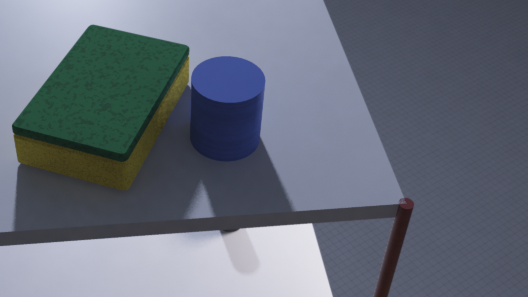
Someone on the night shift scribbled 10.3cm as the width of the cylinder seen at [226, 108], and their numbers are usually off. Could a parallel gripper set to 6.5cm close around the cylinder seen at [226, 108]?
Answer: Yep.
